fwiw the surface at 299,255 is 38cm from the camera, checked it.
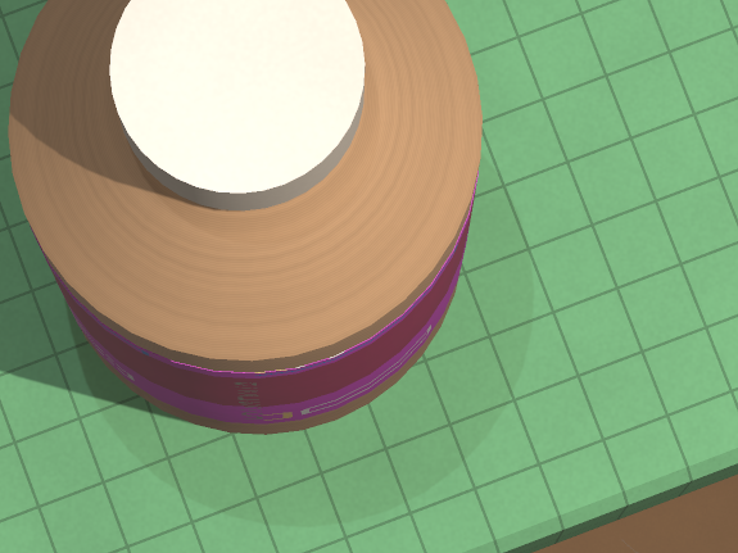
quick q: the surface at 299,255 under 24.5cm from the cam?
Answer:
No
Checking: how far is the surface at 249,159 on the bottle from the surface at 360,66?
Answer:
~1.2cm
